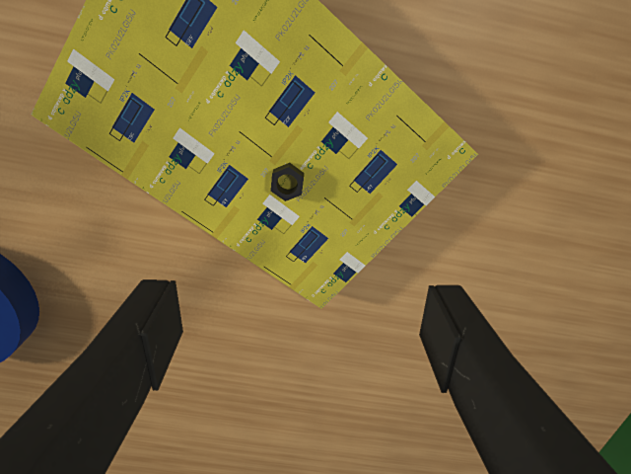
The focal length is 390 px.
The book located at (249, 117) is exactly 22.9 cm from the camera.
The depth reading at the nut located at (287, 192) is 24.4 cm.
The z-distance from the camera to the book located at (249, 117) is 22.9 cm.
